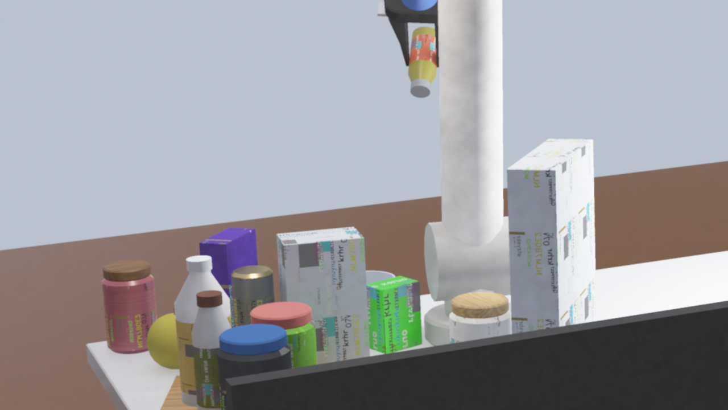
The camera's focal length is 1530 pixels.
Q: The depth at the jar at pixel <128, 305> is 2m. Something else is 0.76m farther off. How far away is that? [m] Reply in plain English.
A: That would be 2.76m.
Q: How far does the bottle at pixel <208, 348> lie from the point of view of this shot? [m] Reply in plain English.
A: The camera is 1.73m from the bottle at pixel <208, 348>.
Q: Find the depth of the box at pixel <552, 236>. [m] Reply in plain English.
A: 1.64m from the camera.
